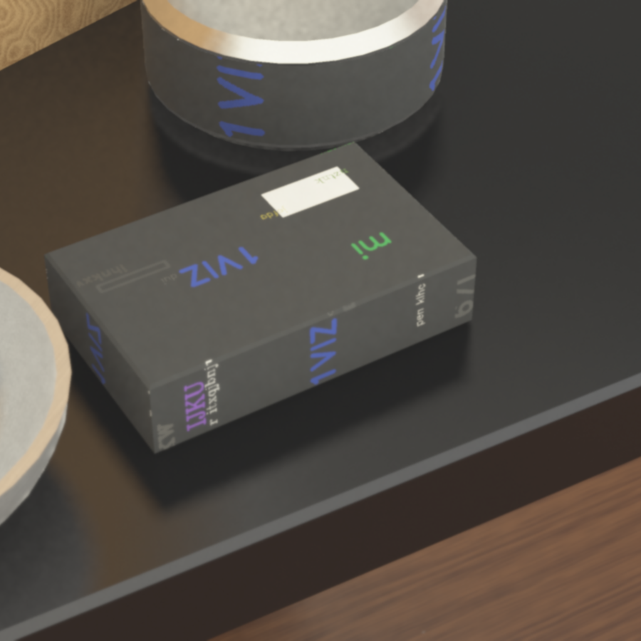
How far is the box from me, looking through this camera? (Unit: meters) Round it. 0.41
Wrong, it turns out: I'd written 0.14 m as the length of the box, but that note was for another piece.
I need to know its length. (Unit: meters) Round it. 0.09
